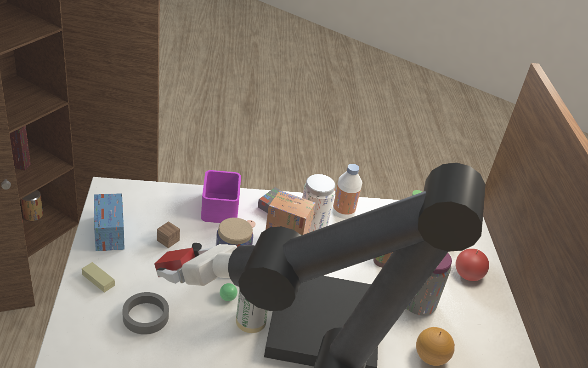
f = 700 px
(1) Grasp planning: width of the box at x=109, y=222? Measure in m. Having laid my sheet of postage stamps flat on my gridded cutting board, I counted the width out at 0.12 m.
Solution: ~0.06 m.
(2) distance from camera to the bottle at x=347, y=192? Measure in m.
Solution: ~1.79 m.
